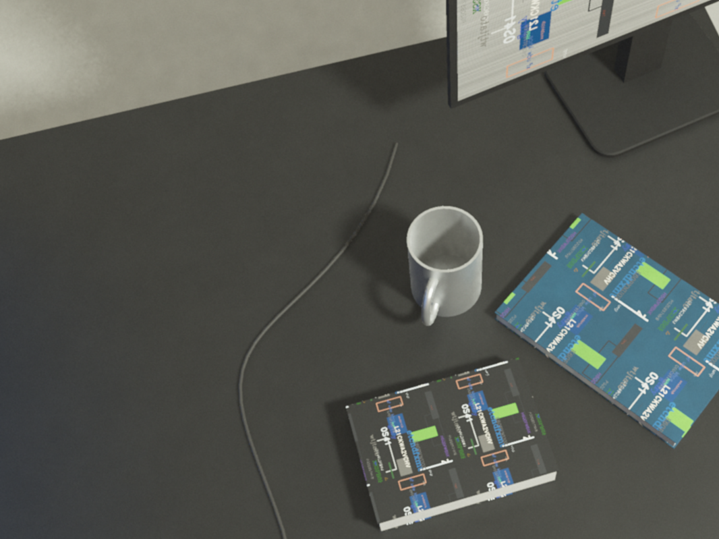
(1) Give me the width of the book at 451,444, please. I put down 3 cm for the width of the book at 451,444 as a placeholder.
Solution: 14 cm
